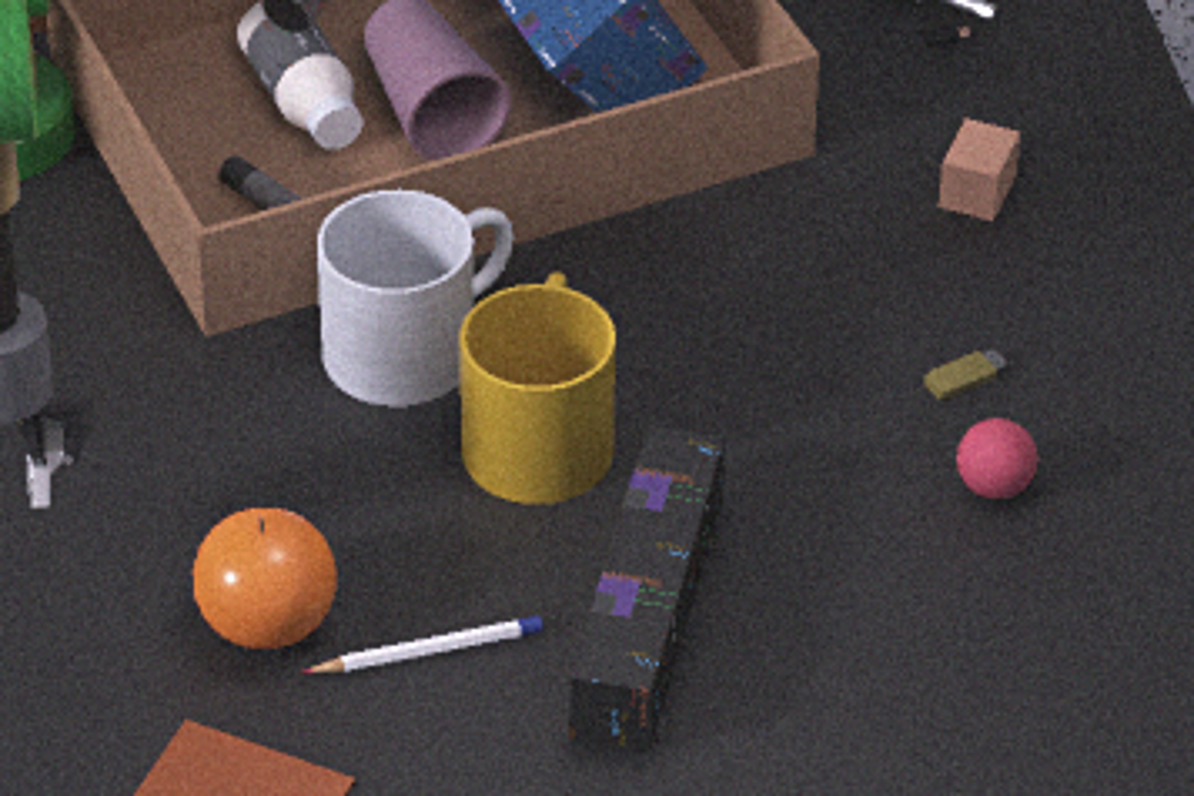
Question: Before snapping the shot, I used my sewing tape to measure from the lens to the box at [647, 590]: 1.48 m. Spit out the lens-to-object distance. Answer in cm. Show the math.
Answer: Distance ≈ 148.0 cm (given)
No estimate is needed, so the answer is 148.0 cm.
